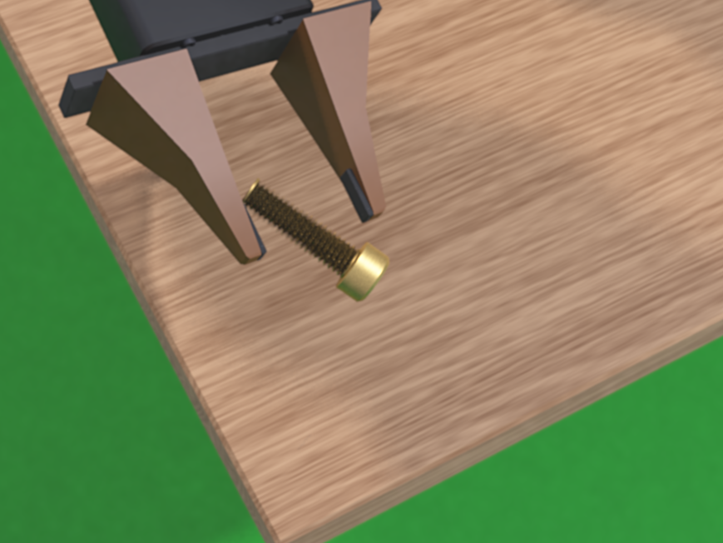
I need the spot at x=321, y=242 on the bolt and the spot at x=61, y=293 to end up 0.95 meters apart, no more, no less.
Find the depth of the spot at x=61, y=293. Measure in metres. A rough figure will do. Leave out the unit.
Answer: 1.48
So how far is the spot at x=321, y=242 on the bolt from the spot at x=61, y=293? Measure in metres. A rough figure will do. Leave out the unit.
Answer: 1.1
